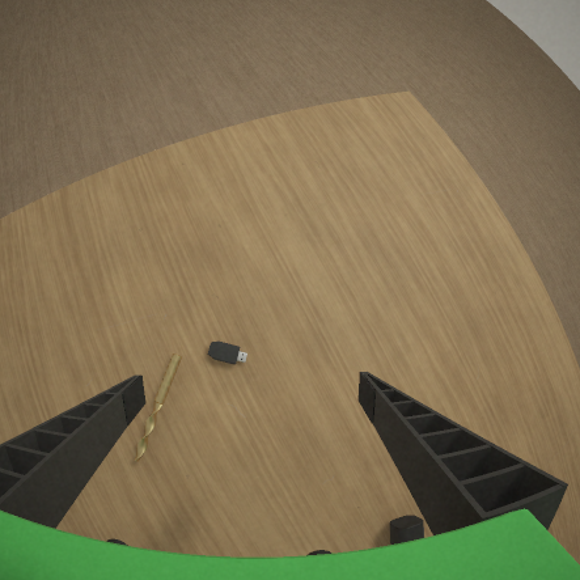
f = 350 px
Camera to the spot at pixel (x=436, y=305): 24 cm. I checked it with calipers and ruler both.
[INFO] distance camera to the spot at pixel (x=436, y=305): 24 cm
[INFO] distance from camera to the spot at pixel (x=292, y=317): 22 cm
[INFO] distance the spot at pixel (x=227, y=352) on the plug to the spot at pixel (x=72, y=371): 10 cm
